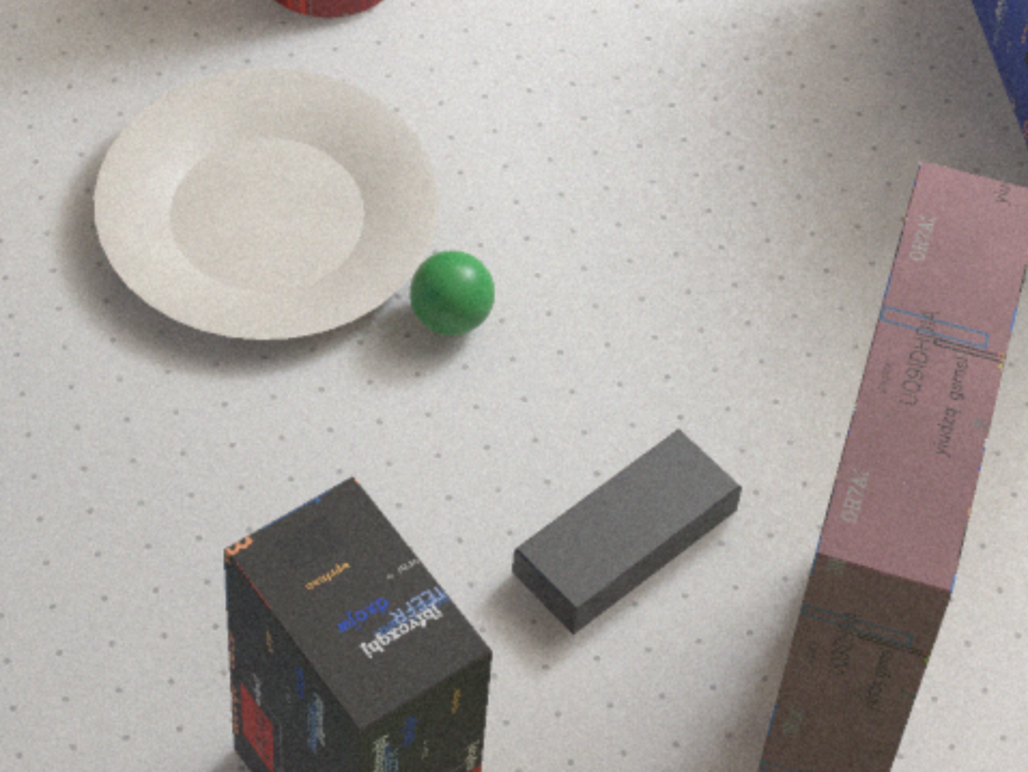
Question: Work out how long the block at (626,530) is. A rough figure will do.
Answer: Roughly 11 cm.

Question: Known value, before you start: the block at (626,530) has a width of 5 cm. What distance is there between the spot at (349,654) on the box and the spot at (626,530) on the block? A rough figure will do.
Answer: Roughly 27 cm.

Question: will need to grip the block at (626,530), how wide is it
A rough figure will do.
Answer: 5 cm.

